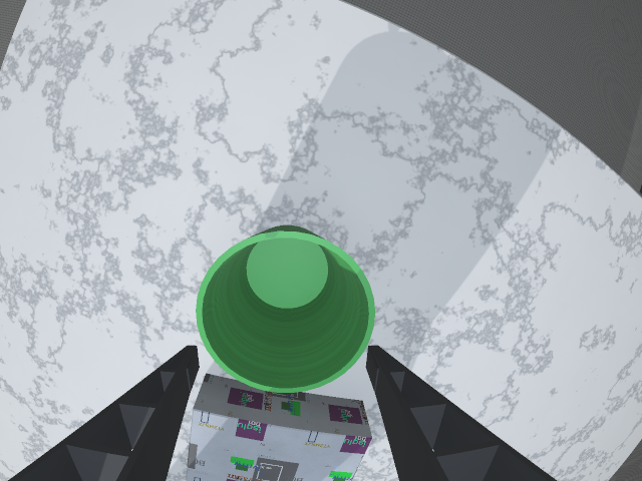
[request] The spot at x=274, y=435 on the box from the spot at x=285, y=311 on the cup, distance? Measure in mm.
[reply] The 3D distance between the spot at x=274, y=435 on the box and the spot at x=285, y=311 on the cup comes to 84 mm.
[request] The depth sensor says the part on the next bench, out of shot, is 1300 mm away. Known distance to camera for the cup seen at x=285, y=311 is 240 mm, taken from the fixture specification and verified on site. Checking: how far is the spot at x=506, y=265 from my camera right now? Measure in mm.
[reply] The depth of the spot at x=506, y=265 is 253 mm.
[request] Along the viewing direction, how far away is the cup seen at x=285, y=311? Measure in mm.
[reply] Seen from the camera, the cup seen at x=285, y=311 lies at a depth of 240 mm.
